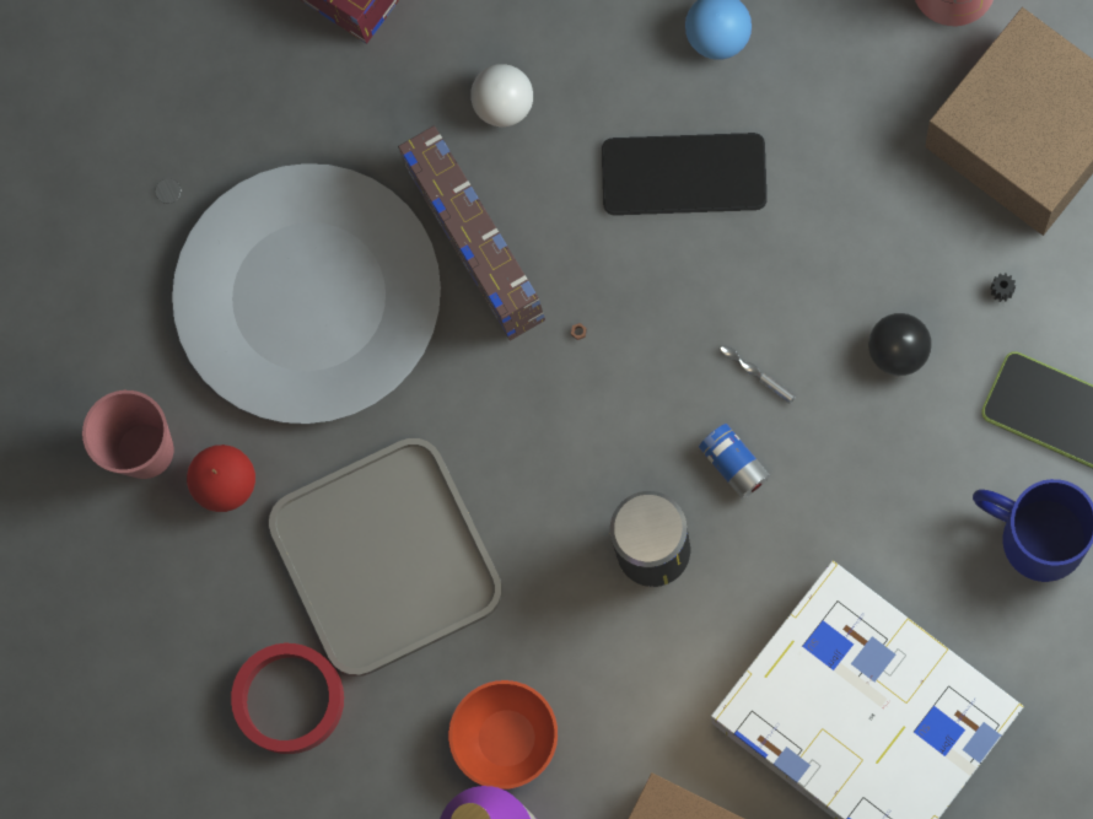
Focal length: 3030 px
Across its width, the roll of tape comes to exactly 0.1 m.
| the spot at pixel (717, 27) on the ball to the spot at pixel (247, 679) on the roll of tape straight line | 0.73 m |
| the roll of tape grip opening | 0.1 m |
